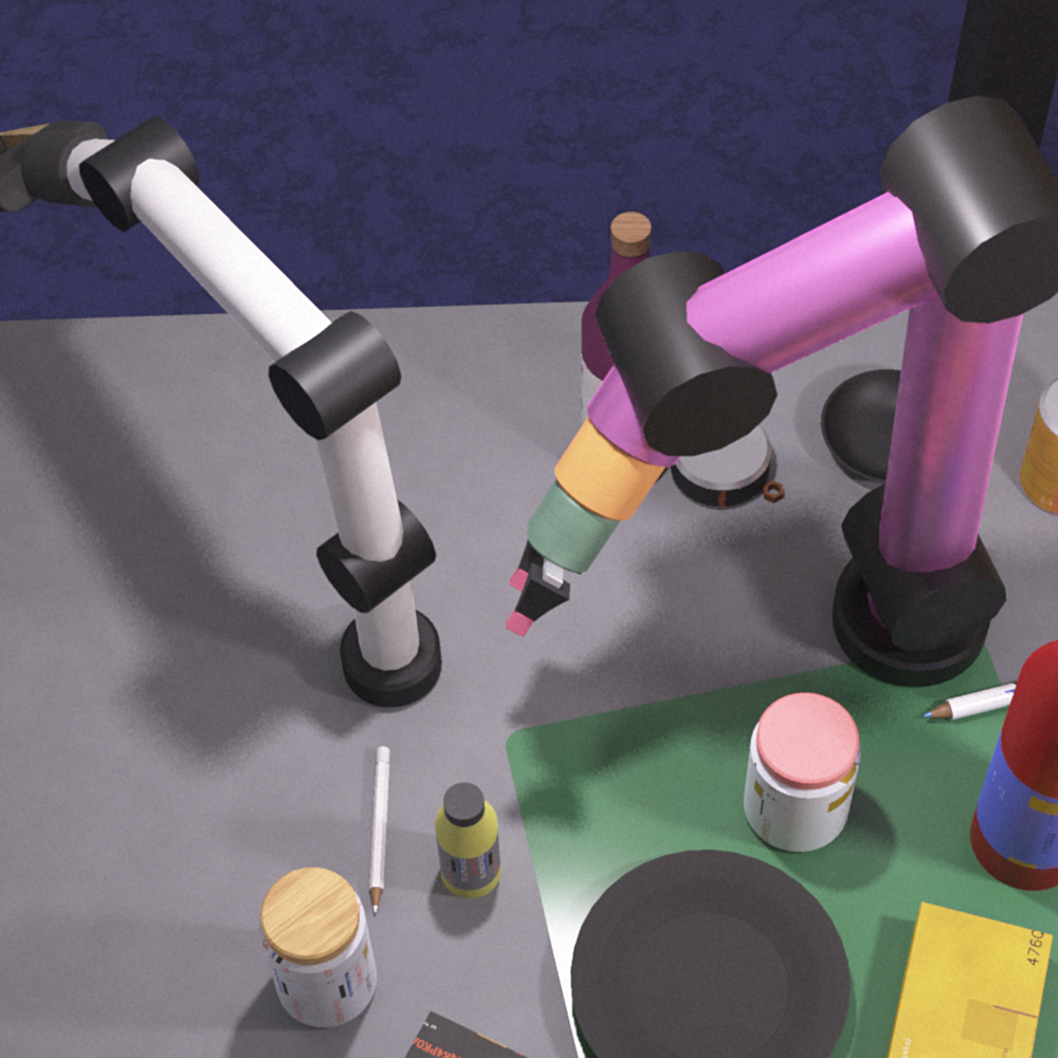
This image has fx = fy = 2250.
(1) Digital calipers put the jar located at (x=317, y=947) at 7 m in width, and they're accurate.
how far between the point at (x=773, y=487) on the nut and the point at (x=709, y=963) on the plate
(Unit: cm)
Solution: approximately 44cm
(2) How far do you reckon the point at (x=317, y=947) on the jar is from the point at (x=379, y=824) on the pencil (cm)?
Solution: approximately 20cm
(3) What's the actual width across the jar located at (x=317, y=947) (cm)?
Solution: It looks closer to 7cm, so I'd double-check that 7 m.
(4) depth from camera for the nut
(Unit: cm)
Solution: approximately 192cm
